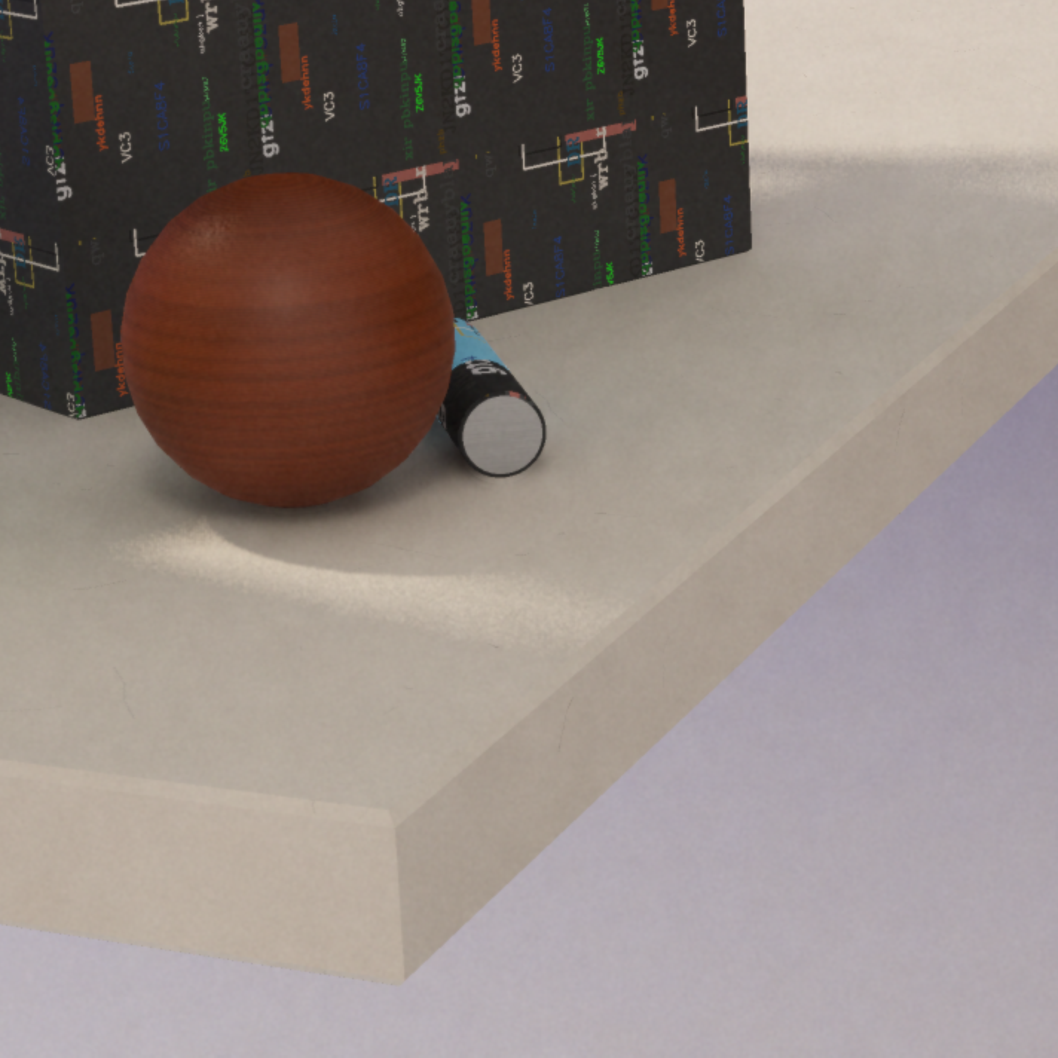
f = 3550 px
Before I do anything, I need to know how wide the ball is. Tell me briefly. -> Around 0.066 meters across.
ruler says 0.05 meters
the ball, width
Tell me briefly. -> 0.05 meters wide.
